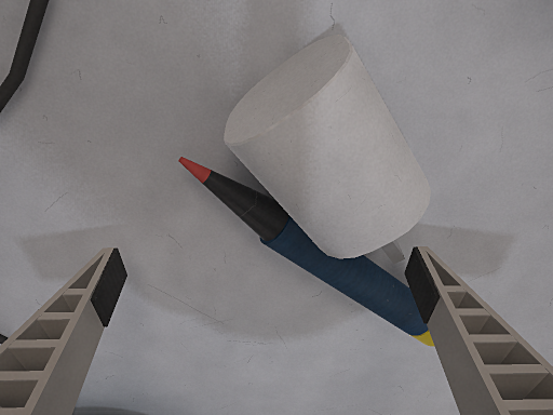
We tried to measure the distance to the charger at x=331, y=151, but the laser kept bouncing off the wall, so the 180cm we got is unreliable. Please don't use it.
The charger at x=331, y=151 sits 8.2cm from the camera.
